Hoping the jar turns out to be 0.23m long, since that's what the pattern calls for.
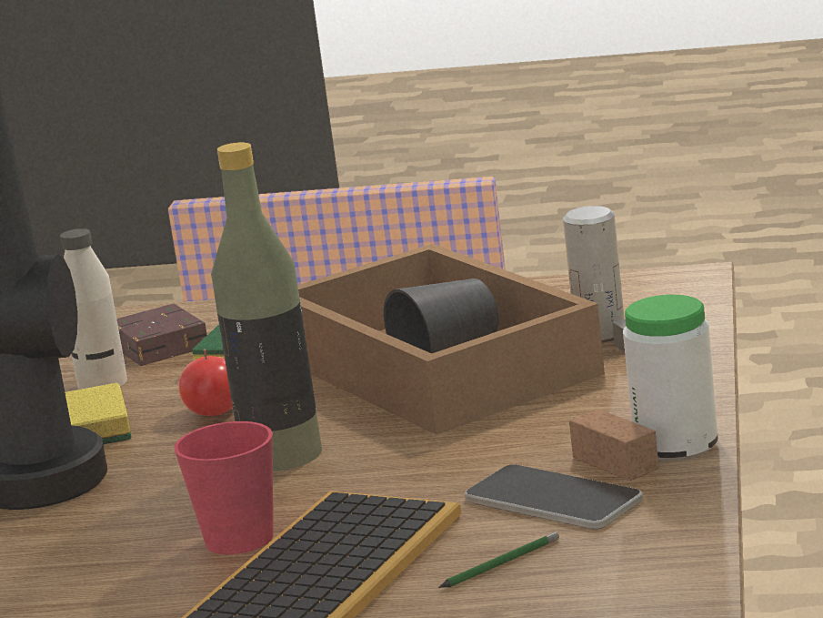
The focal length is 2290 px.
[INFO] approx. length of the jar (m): 0.15
